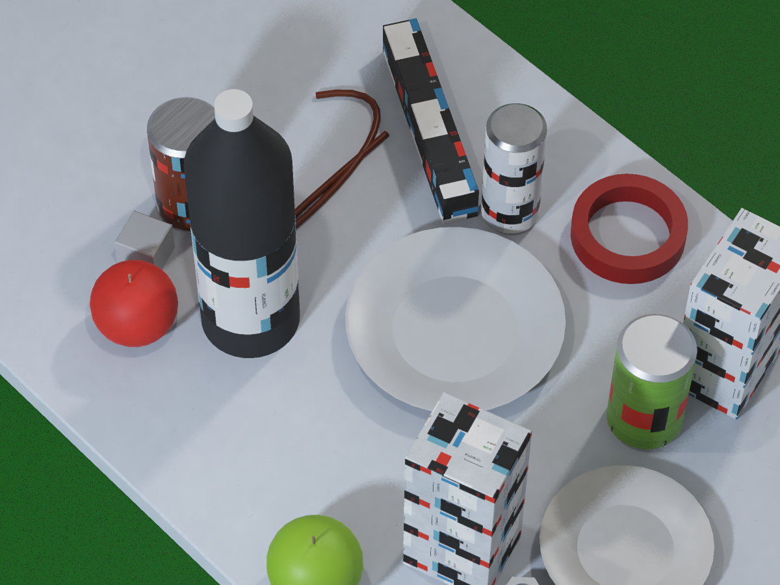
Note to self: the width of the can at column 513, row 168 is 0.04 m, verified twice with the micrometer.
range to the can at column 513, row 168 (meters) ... 1.64
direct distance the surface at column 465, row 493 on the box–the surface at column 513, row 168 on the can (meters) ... 0.28
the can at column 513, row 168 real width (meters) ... 0.04
